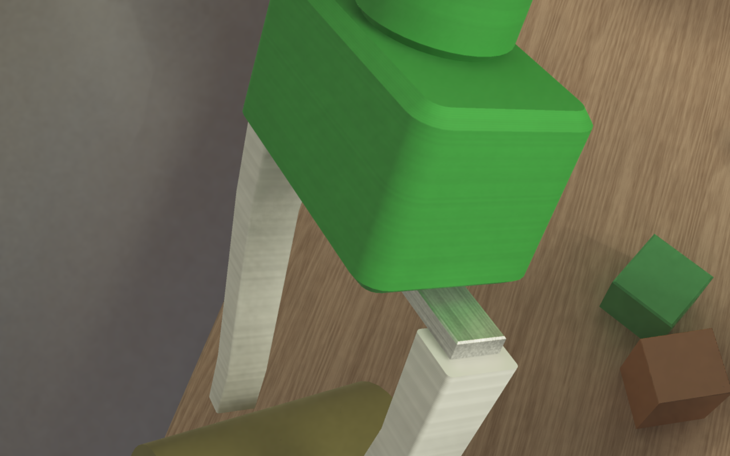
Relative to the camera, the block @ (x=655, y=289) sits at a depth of 62.6 centimeters.
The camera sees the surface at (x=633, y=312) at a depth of 63.9 centimeters.
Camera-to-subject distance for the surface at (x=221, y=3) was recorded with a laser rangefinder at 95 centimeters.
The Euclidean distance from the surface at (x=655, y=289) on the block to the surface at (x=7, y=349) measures 45.9 centimeters.
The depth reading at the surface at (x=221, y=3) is 95 centimeters.
